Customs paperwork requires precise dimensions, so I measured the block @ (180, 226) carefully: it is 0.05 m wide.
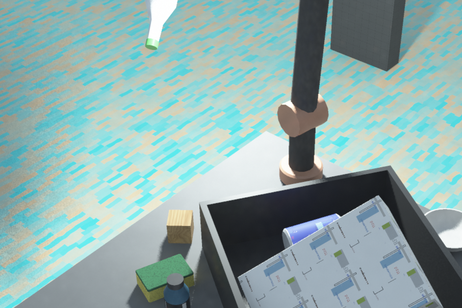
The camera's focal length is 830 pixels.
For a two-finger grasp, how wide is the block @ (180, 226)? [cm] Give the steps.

True size ≈ 5.0 cm, as given
There's nothing to calculate: the width is 5.0 cm.
